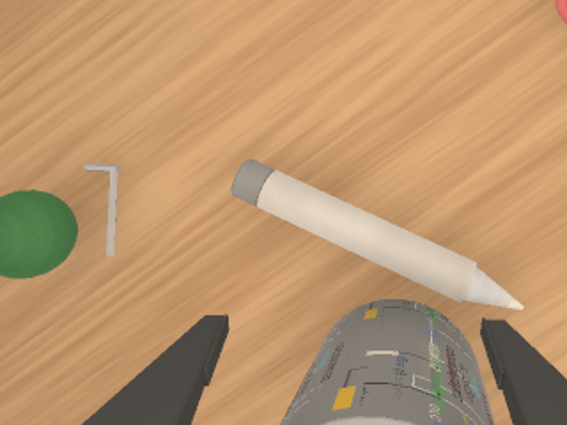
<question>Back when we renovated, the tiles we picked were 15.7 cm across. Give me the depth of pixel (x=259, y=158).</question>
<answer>23.6 cm</answer>
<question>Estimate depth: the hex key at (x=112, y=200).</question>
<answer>25.5 cm</answer>
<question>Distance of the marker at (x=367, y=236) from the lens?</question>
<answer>20.8 cm</answer>
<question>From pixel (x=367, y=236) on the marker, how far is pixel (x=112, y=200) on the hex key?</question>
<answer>12.7 cm</answer>
